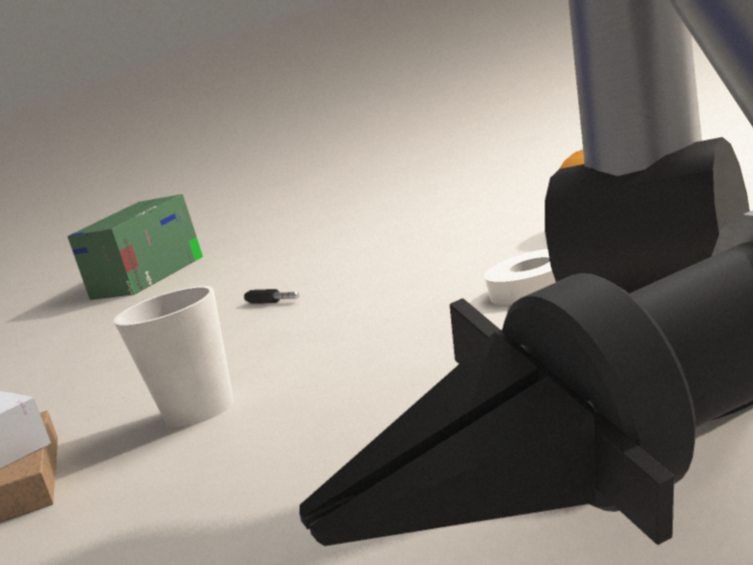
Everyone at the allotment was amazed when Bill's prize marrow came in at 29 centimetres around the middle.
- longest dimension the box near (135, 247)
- About 13.6 centimetres
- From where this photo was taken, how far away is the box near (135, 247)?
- About 146.8 centimetres
